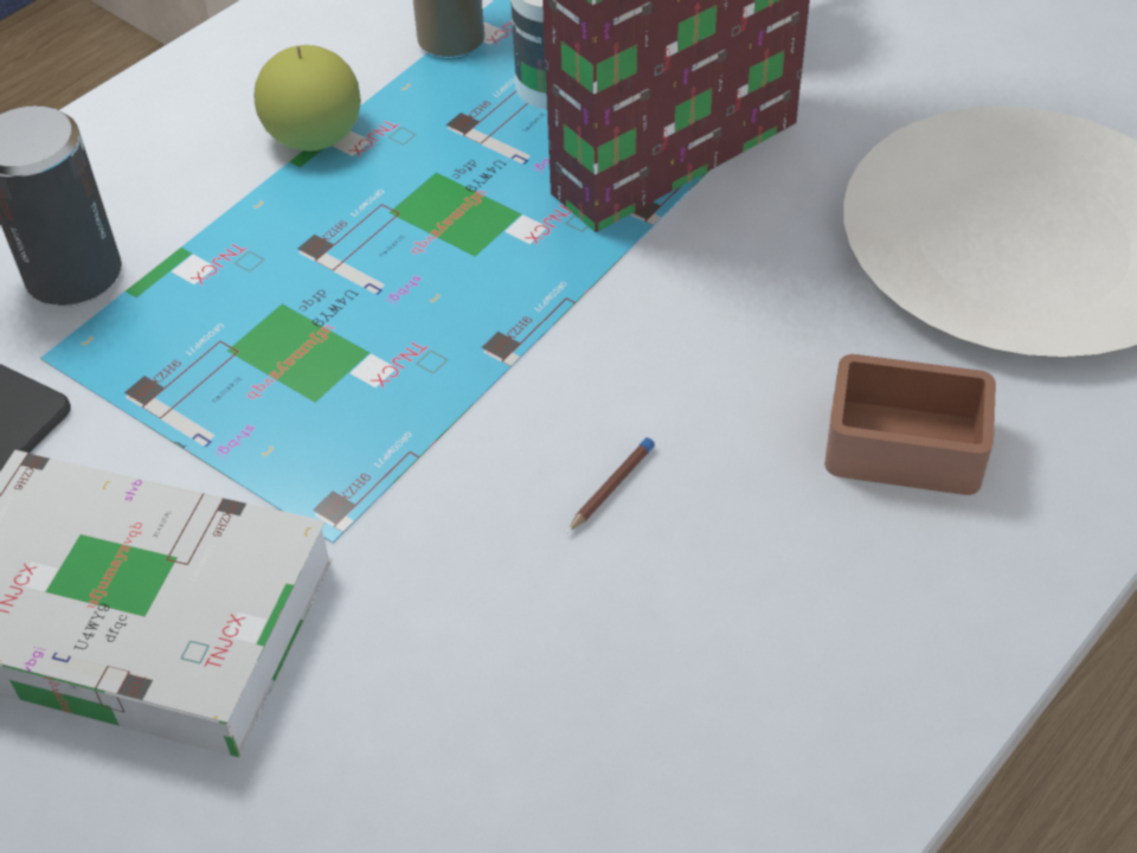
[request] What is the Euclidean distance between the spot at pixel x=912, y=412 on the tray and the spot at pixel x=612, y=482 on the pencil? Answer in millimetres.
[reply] 195
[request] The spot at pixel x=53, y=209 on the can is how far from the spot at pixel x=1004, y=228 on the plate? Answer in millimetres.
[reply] 629
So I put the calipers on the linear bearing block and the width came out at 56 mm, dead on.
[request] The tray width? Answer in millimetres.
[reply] 94
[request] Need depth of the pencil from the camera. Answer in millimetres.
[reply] 950
